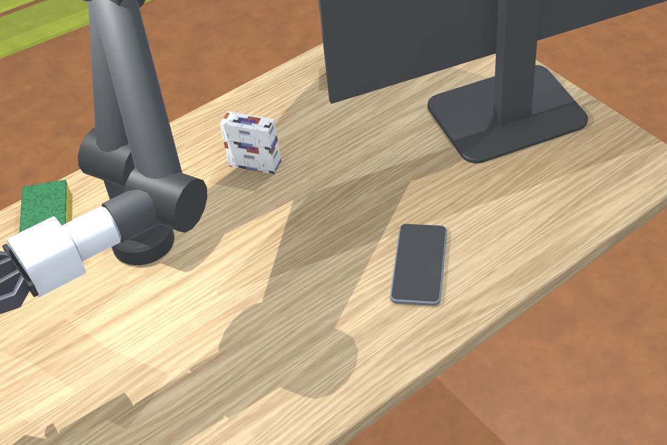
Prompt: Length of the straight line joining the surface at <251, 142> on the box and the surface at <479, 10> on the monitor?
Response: 1.3 feet

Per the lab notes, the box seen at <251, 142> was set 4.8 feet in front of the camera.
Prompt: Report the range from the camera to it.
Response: 4.8 feet

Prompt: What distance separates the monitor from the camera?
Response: 4.6 feet

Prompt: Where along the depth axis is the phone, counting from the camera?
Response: 4.4 feet

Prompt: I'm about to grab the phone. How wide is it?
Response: 0.2 feet

